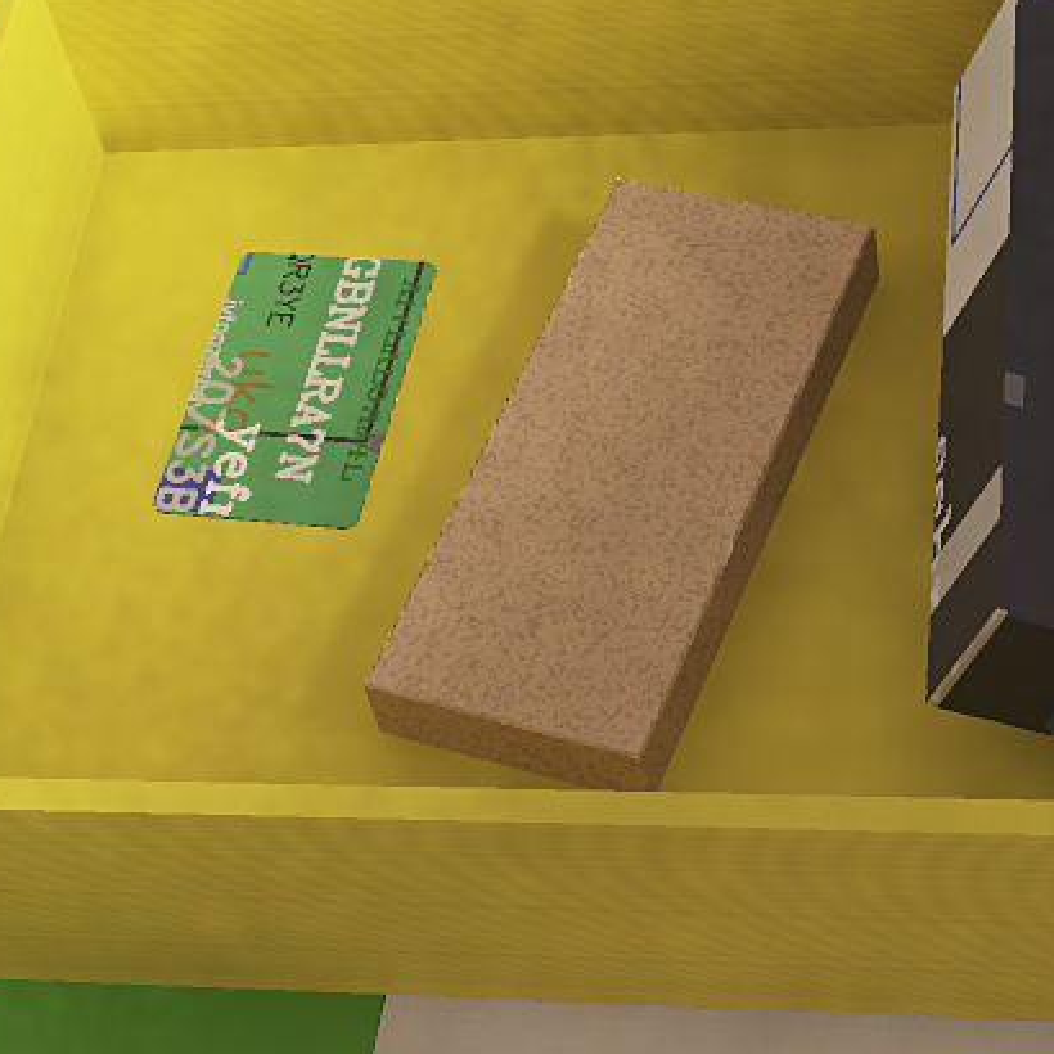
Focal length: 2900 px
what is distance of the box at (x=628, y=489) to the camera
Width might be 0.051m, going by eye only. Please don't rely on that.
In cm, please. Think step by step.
Physical span ≈ 6.9 cm
Edge pixels: (498, 422), (764, 538)
Apparent span = √((764 - 498)² + (538 - 422)²) = 290 px
Distance from the camera = focal length · physical span / apparent span = 2900 · 6.9 / 290 = 69.0 cm
